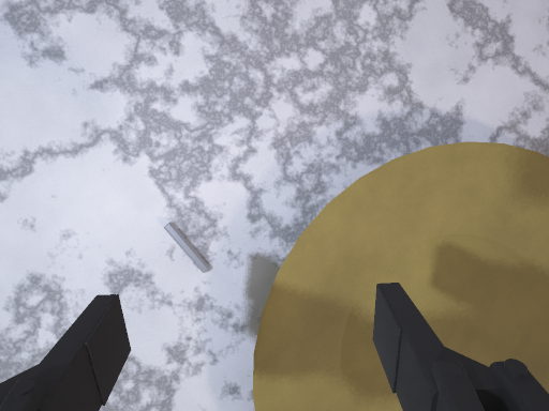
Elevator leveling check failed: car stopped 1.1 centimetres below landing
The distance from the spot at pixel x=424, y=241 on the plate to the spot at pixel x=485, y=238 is 4 centimetres.
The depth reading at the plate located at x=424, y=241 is 24 centimetres.
